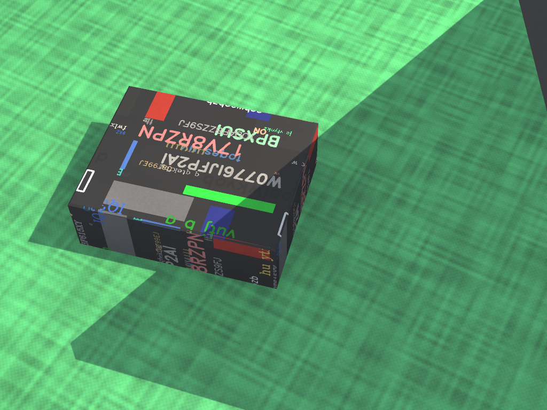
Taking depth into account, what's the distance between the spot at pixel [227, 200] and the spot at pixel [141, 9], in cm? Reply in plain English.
Around 15.3 centimetres, point to point.
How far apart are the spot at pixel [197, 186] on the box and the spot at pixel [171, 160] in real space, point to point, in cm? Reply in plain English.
About 1.7 centimetres, straight-line.
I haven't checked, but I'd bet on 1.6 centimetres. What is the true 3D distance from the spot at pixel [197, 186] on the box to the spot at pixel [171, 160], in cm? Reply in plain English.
I'd say 1.7 centimetres.
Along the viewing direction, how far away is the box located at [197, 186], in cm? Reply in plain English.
34.4 centimetres.
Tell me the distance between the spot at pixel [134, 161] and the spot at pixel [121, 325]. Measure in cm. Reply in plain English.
About 6.5 centimetres.
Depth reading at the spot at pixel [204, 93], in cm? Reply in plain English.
41.2 centimetres from the camera.
